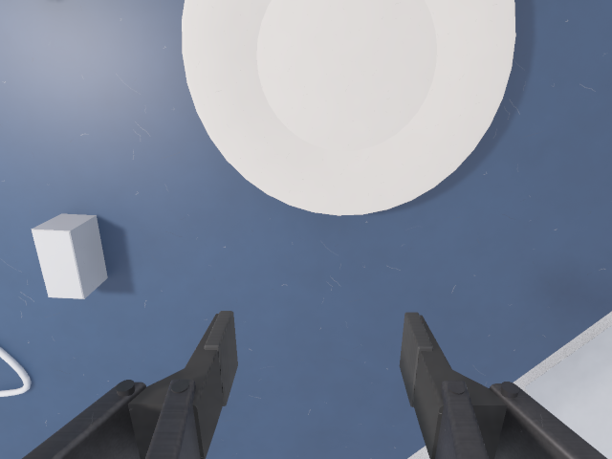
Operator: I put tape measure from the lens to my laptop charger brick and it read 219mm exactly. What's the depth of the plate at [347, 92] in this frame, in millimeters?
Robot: 283mm
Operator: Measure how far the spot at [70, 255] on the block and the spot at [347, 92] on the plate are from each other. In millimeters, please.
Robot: 252mm
